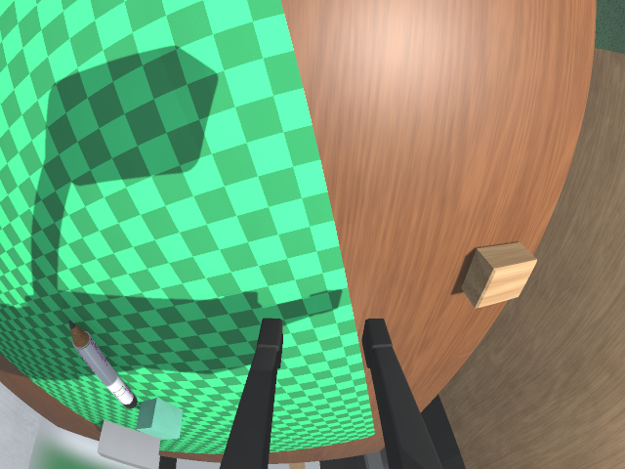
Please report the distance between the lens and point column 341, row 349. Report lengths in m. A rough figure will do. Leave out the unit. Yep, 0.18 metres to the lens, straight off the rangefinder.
0.18

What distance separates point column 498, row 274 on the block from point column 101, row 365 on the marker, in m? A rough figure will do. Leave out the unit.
0.28

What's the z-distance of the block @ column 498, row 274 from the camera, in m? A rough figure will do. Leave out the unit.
0.13

